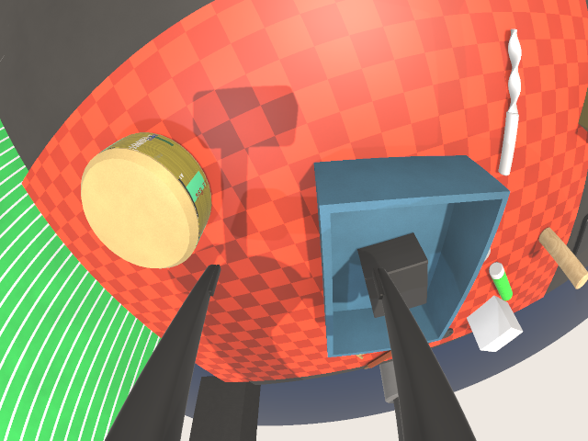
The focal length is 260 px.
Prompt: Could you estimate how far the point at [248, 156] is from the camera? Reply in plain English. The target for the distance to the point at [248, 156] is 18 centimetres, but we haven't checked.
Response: Roughly 14.4 centimetres from the viewpoint.

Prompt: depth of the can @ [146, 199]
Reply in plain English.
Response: Approximately 12 centimetres.

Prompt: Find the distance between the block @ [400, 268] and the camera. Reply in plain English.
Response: Looks like 14.9 centimetres.

